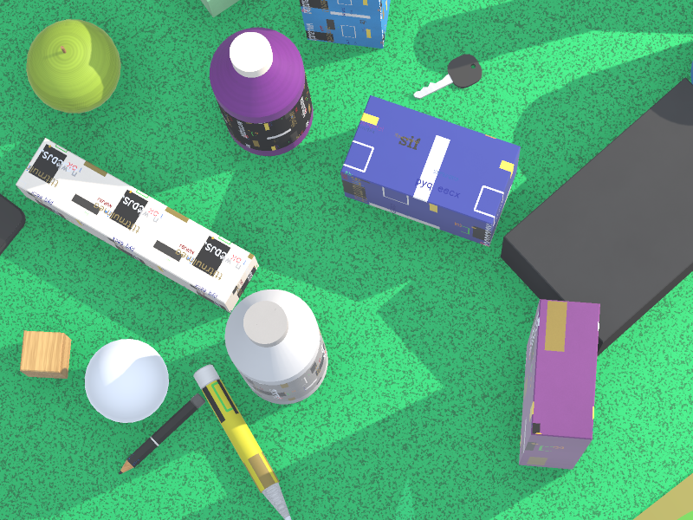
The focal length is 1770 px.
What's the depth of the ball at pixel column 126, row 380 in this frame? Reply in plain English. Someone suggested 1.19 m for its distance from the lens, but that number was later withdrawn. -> The depth is 1.3 m.
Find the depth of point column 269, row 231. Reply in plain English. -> I'd say 1.38 m.
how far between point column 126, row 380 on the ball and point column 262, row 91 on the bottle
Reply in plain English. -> I'd say 0.23 m.
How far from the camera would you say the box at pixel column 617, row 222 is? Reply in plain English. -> Somewhere near 1.3 m.
